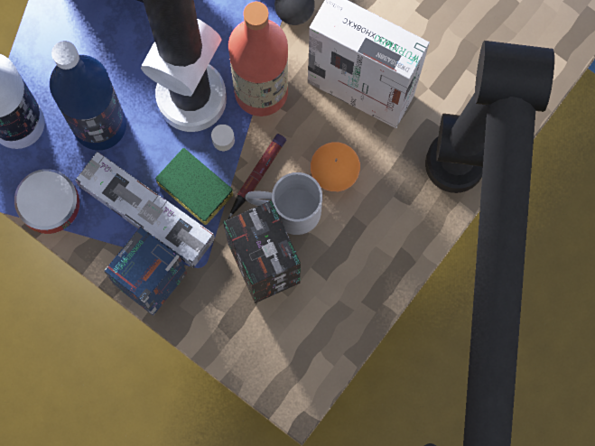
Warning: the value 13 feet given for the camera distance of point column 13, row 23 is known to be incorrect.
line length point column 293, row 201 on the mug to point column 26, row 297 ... 3 feet
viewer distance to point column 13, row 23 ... 9 feet
